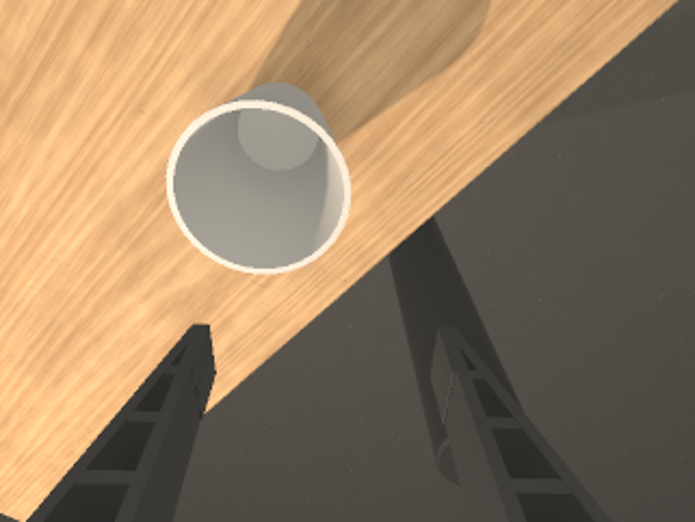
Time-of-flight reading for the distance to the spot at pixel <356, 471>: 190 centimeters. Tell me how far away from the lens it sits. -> 190 centimeters.
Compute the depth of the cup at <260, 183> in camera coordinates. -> 28.3 centimeters.
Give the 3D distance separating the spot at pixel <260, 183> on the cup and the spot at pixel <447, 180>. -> 11.8 centimeters.
